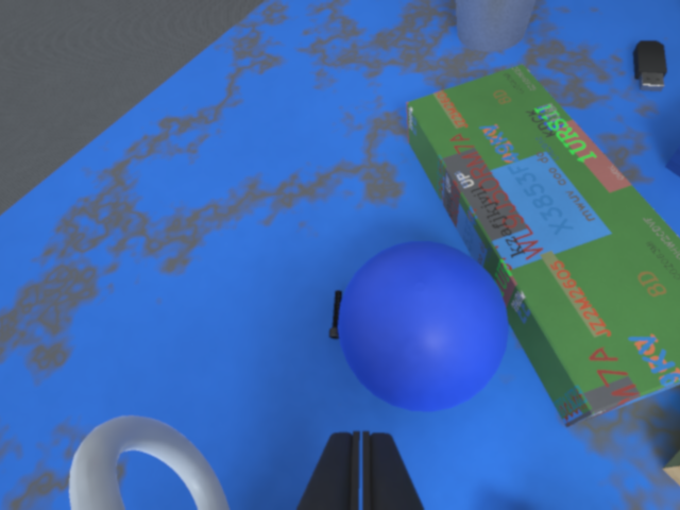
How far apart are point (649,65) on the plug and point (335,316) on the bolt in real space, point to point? 252 millimetres
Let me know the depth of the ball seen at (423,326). 135 millimetres
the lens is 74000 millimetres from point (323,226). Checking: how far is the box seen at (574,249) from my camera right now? 173 millimetres
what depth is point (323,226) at 74000 millimetres can't be right. It looks like about 242 millimetres.
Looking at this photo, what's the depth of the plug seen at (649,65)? 253 millimetres
